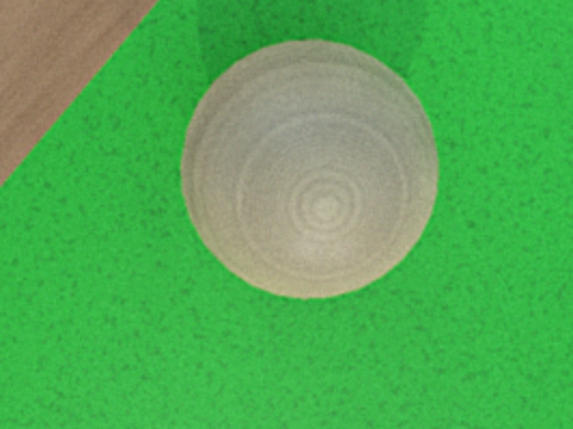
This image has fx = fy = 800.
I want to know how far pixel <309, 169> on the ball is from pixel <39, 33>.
10 centimeters
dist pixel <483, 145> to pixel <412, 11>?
5 centimeters
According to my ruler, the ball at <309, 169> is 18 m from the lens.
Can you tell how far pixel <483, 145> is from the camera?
25 centimeters
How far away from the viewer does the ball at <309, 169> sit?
About 18 centimeters, going by the photo. Is 18 m a typo?
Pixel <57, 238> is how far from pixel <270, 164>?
10 centimeters
